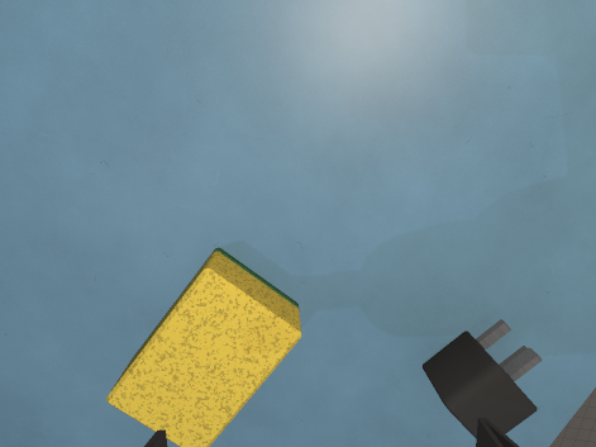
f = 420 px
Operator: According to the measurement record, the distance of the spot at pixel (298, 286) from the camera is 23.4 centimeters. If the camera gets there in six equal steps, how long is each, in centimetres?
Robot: 3.9 centimeters
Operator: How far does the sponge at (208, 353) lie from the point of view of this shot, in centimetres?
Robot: 20 centimeters
